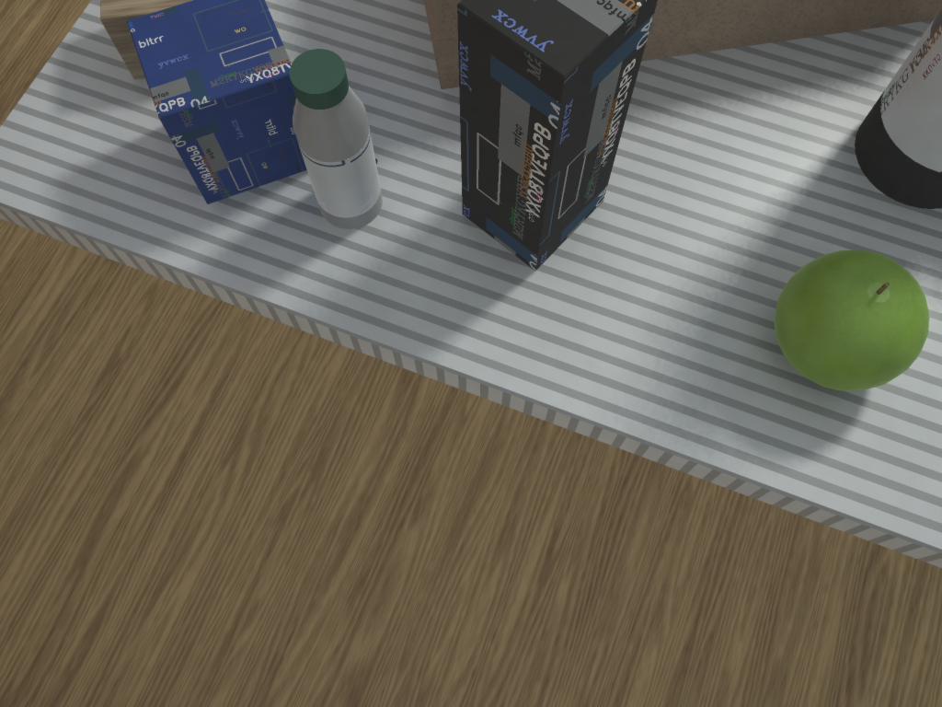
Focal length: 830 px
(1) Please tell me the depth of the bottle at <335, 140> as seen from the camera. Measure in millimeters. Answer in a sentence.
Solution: The bottle at <335, 140> has a depth from the camera of 470 mm.
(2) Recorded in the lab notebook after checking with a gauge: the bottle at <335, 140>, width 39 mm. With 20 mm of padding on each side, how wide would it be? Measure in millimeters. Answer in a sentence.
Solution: It works out to 79 mm.
